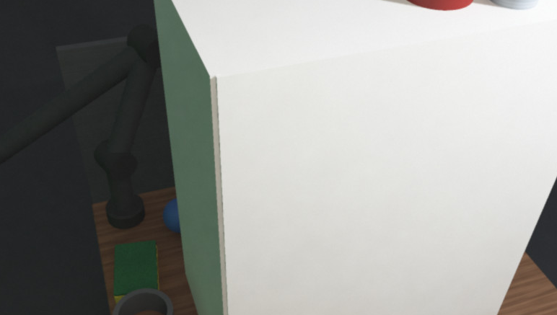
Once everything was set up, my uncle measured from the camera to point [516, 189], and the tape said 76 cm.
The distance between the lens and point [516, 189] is 76 cm.
